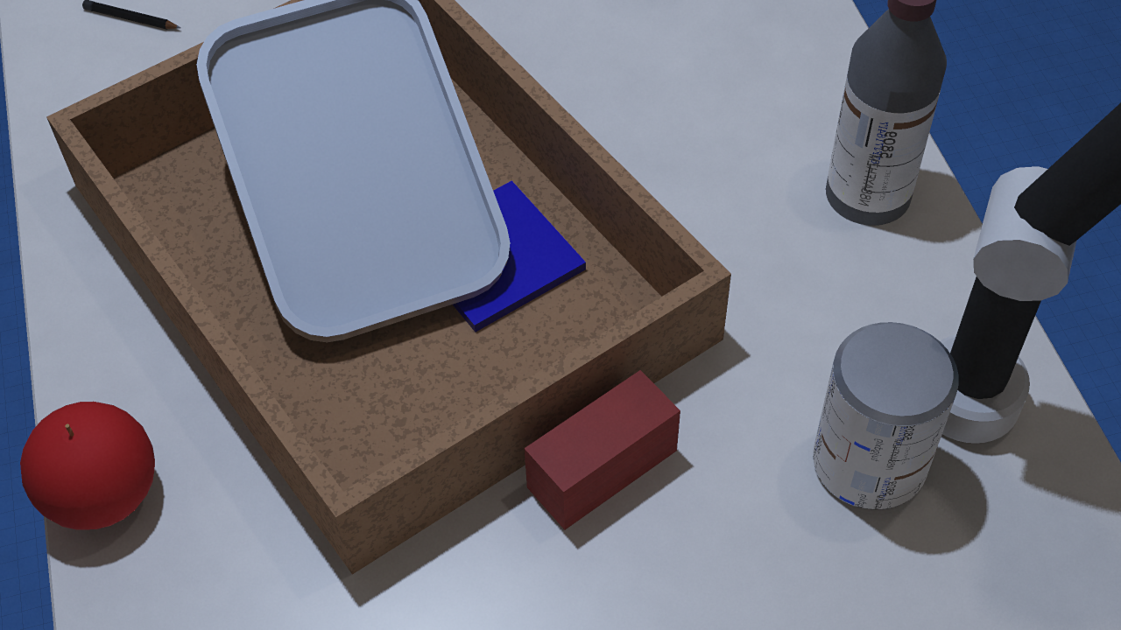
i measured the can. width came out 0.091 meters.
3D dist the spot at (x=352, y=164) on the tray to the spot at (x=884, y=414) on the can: 0.528 meters
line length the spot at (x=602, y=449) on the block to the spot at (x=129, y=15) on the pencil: 0.739 meters
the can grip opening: 0.091 meters
